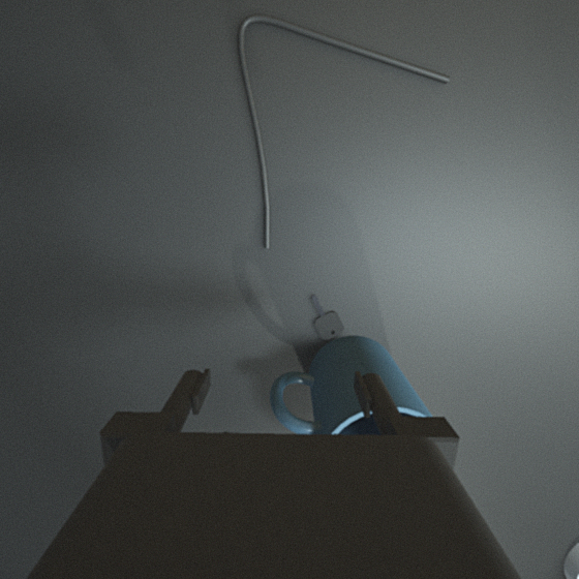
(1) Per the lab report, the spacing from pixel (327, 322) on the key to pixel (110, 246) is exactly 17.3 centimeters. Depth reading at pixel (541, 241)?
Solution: 24.2 centimeters
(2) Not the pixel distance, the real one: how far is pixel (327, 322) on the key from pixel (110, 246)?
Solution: 17.3 centimeters
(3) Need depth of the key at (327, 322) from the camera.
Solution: 25.4 centimeters
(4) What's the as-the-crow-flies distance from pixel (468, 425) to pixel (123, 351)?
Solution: 29.7 centimeters
